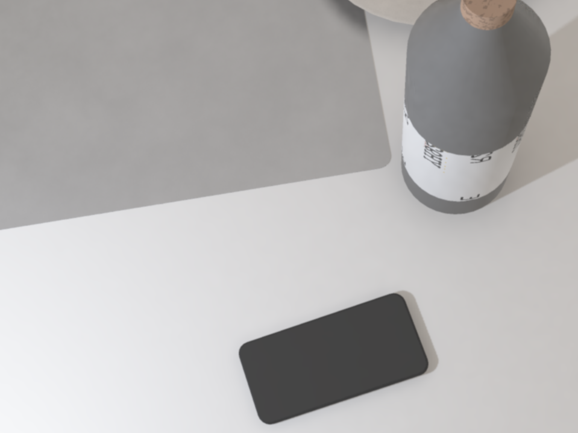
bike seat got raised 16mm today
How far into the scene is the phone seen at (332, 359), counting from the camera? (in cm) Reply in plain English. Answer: The camera is 82.8 cm from the phone seen at (332, 359).
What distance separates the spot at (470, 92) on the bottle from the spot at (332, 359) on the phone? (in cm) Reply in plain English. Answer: About 29 cm, straight-line.
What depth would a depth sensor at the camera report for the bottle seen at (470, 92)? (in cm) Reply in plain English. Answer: The bottle seen at (470, 92) sits about 62.1 cm away.
